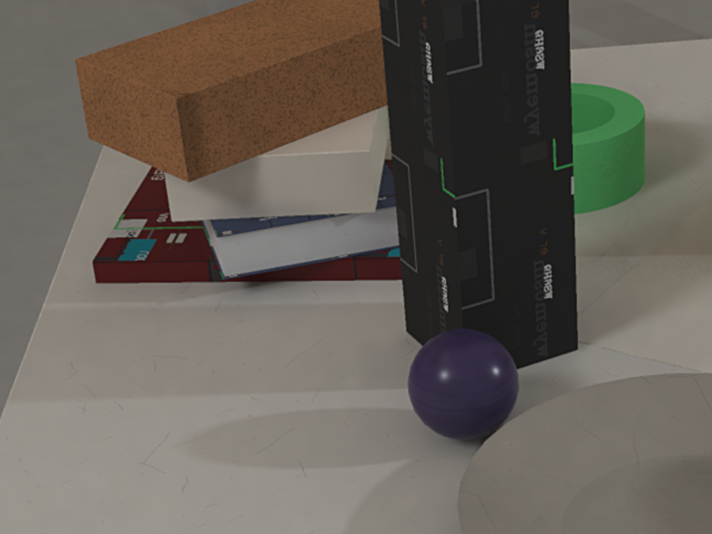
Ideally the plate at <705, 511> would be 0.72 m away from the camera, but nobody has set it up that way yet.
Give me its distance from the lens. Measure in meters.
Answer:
0.789
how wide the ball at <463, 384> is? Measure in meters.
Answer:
0.055
